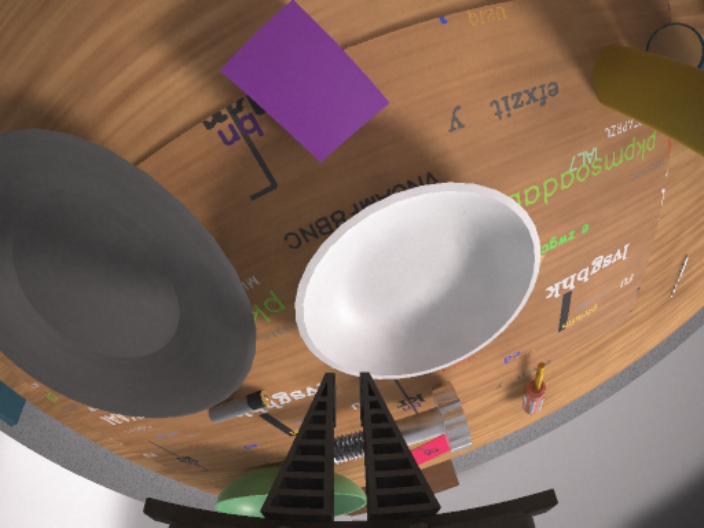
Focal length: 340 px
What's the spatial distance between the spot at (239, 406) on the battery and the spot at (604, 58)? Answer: roughly 10 inches
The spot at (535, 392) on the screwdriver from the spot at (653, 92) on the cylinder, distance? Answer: roughly 9.2 inches
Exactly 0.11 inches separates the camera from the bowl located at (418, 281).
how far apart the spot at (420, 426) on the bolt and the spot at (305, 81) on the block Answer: roughly 7.7 inches
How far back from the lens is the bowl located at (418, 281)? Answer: I think there's been a mix-up: it looks like 5.8 inches, not 0.11 inches.
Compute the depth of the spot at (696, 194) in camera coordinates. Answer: roughly 6 inches
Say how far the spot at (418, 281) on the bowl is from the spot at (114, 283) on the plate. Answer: roughly 5.3 inches
